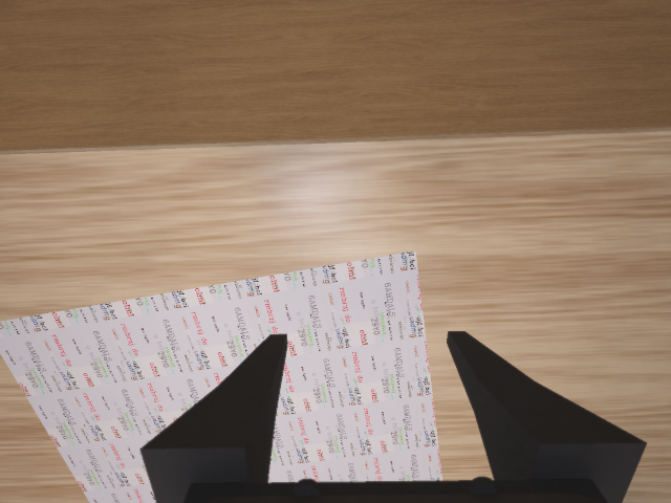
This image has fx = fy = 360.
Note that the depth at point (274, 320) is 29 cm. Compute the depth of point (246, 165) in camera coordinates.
24.8 cm.
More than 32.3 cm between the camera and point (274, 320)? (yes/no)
No.
